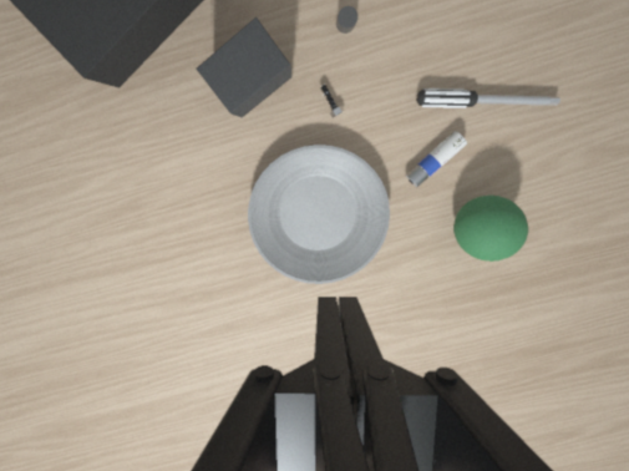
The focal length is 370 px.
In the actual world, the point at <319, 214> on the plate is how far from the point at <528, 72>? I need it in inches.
10 inches

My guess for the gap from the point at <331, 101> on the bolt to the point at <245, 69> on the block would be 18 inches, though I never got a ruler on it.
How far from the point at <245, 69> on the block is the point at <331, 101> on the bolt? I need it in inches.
4 inches

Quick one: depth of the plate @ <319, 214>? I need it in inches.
16 inches

